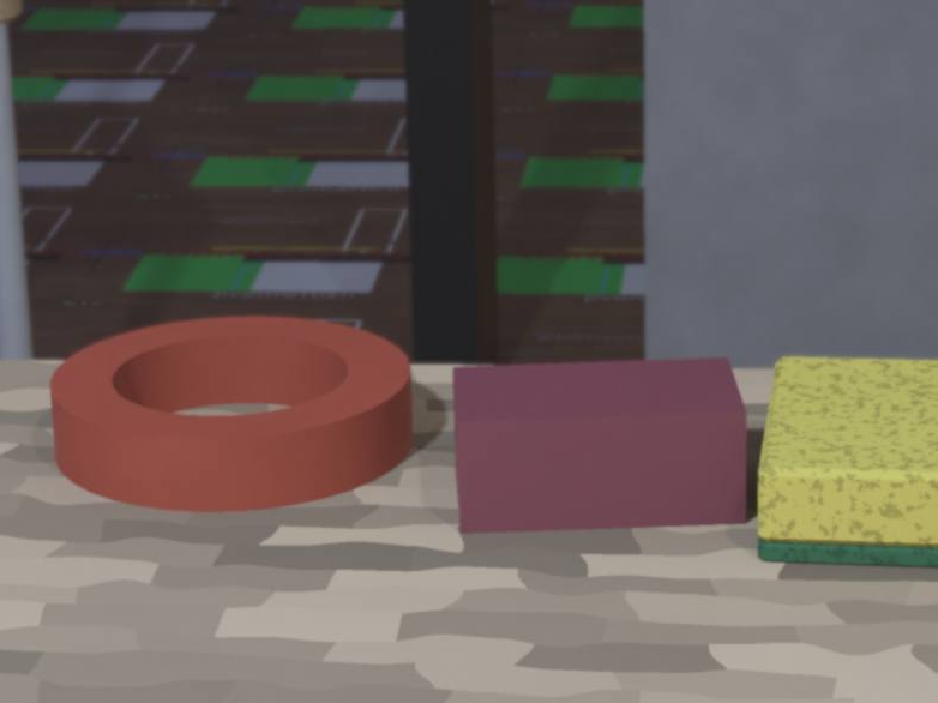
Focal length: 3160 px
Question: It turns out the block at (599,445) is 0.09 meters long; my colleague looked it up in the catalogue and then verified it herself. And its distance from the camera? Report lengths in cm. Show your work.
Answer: Real size: about 9.0 cm (as stated)
Edges: (454, 450), (745, 440)
Apparent size = sqrt((745 - 454)^2 + (450 - 440)^2) = 291 px
Depth = focal length * real size / apparent size = 3160 * 9.0 / 291 = 97.7 cm
